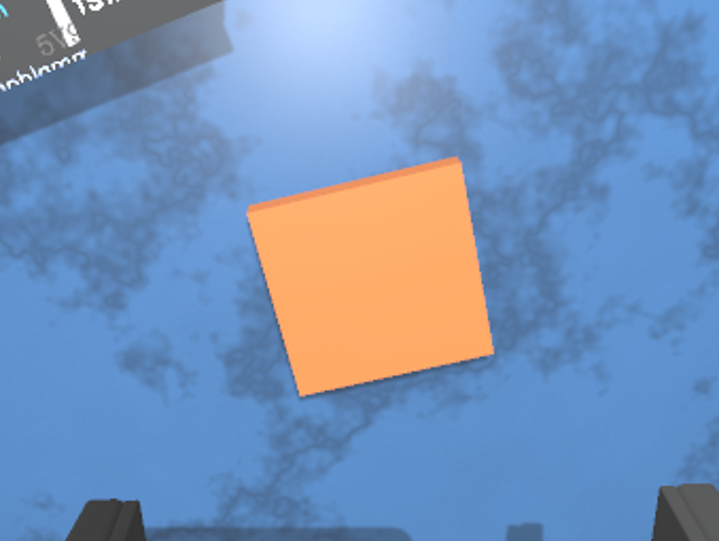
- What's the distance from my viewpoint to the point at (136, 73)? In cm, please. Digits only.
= 18.1
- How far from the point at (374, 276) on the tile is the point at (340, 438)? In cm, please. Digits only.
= 4.9
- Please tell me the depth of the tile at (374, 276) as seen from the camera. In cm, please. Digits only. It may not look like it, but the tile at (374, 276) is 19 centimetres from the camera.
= 19
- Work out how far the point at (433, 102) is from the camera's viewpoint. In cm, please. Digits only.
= 18.2
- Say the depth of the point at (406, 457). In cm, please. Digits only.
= 21.5
